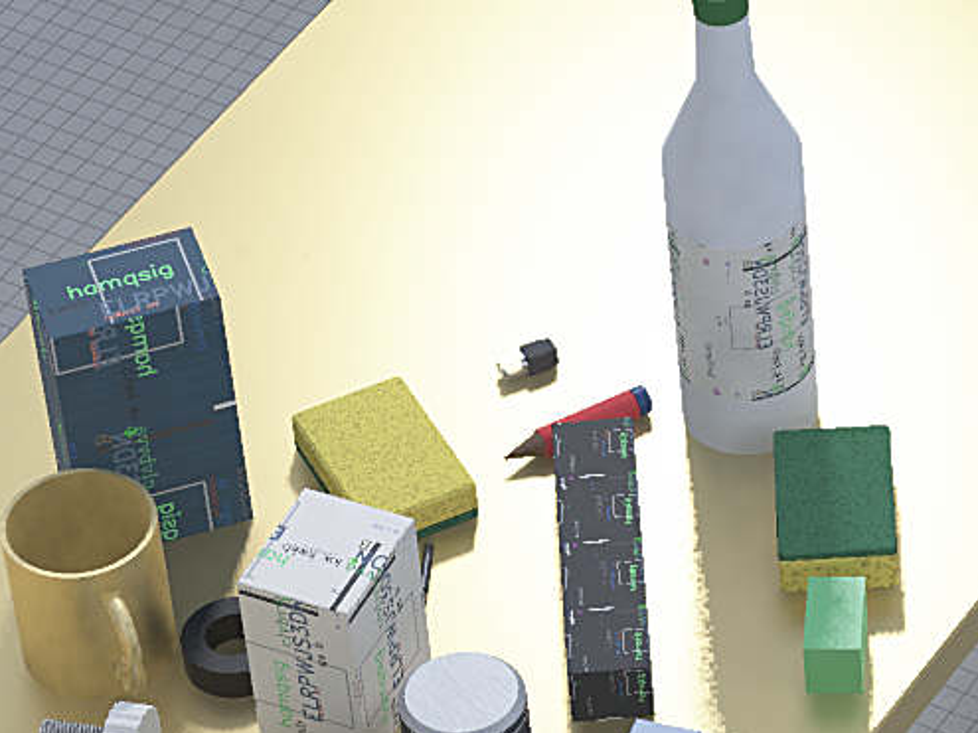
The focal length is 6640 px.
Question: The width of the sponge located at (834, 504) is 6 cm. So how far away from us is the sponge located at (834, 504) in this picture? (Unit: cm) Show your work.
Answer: Real span ≈ 6.0 cm (from the question)
Edge pixels: (777, 511), (893, 505)
Span in pixels = √((893 − 777)² + (511 − 505)²) = 116 px
Depth = focal length × real span / span in pixels = 6640 × 6.0 / 116 = 343.4 cm
